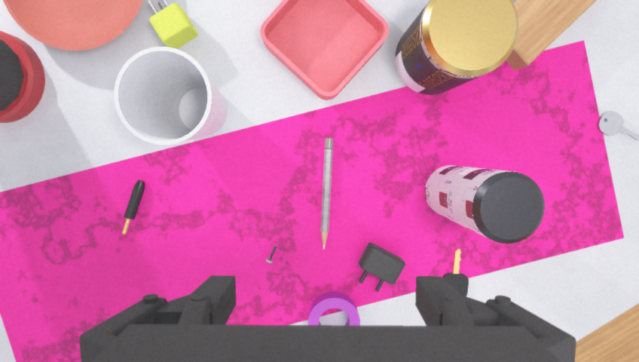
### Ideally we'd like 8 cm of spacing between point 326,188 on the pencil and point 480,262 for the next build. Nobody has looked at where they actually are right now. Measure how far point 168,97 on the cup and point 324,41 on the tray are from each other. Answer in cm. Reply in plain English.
It's about 16 cm.

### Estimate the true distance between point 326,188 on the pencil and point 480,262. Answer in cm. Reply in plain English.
About 18 cm.

